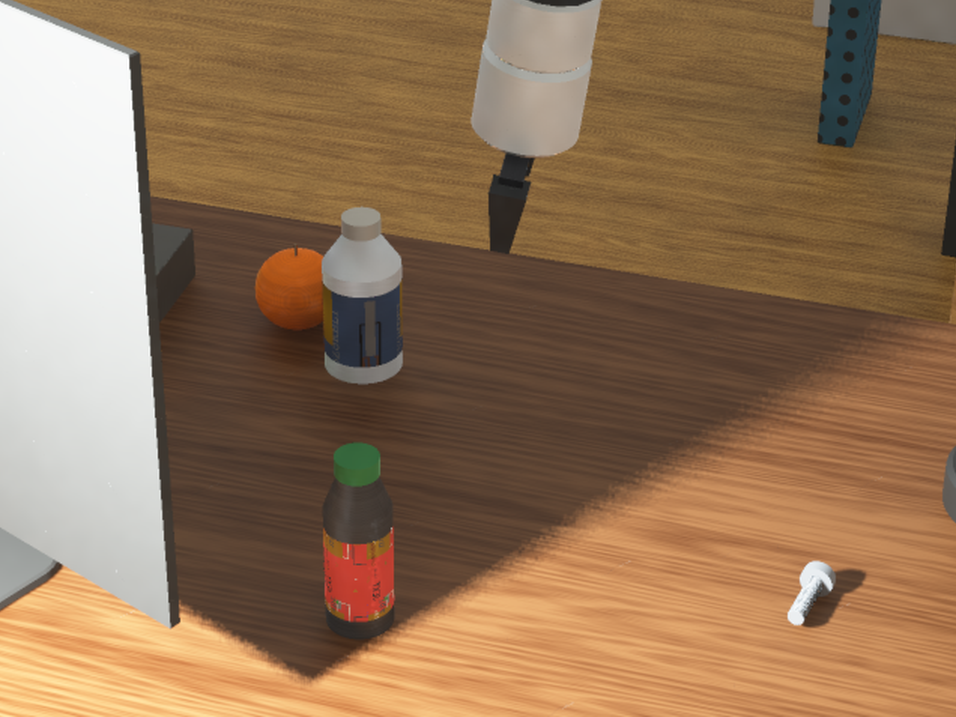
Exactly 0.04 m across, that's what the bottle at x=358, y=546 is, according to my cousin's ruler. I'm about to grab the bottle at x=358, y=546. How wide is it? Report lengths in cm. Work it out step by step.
Physical size = 4.0 cm (given)
Answer: 4.0 cm
